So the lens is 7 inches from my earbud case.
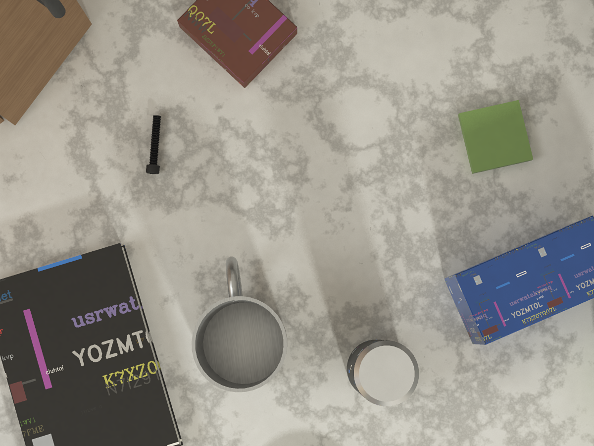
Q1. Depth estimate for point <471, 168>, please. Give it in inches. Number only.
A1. 44.7

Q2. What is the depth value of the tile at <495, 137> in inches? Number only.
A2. 44.7

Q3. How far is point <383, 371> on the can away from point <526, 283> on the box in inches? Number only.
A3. 6.2

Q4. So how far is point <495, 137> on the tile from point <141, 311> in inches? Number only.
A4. 14.3

